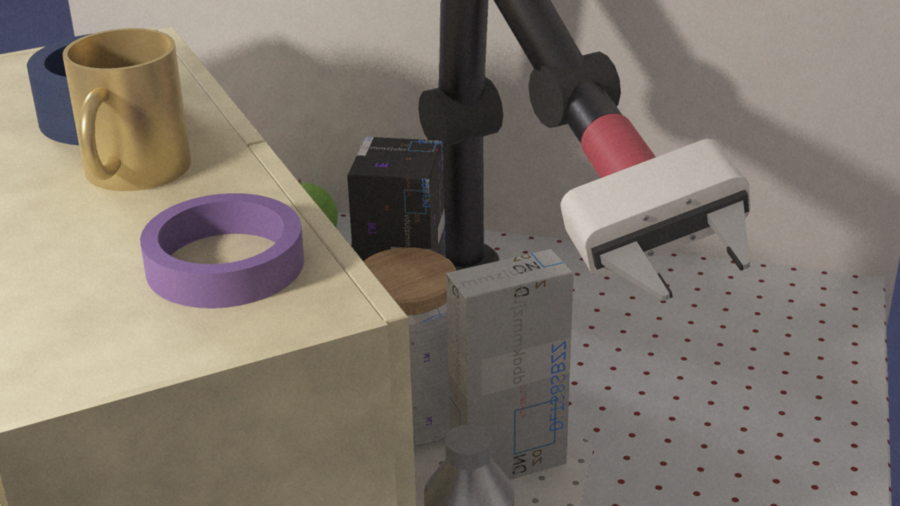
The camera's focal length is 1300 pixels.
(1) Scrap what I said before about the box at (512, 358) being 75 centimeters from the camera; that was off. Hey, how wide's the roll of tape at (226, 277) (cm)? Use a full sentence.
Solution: The span of the roll of tape at (226, 277) from edge to edge is 9 centimeters.
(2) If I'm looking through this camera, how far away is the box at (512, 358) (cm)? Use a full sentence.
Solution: The depth at the box at (512, 358) is 97 centimeters.
